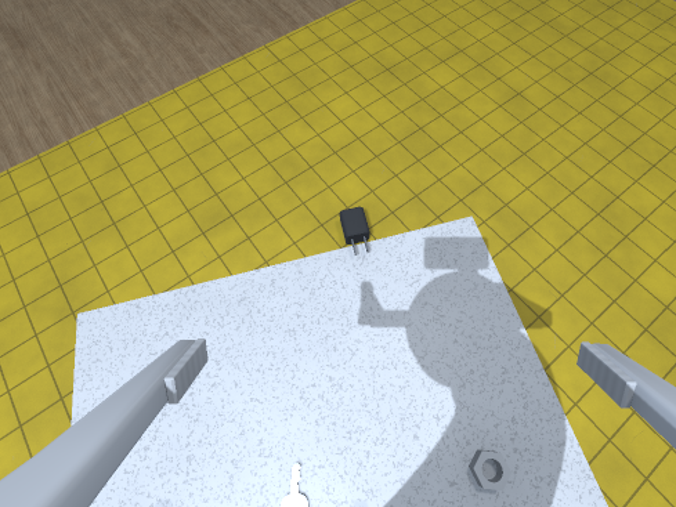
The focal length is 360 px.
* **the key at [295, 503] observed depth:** 0.283 metres
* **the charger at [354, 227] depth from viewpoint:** 0.358 metres
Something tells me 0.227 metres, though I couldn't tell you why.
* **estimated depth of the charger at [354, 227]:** 0.358 metres
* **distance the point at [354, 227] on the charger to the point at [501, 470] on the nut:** 0.242 metres
